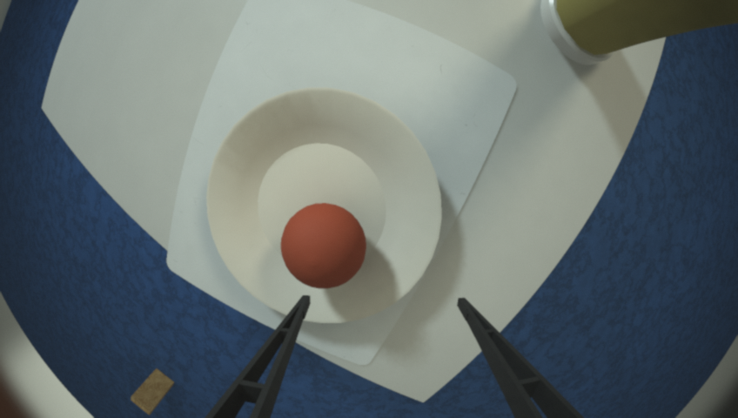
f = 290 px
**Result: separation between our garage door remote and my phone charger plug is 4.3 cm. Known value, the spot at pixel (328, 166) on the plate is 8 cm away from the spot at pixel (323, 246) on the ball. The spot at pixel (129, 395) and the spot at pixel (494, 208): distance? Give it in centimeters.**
About 271.5 cm.

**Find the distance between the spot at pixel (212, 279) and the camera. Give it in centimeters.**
About 27.9 cm.

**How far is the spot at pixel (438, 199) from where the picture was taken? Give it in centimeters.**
About 22 cm.

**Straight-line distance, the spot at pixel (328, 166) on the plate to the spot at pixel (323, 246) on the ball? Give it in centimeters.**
8 cm.

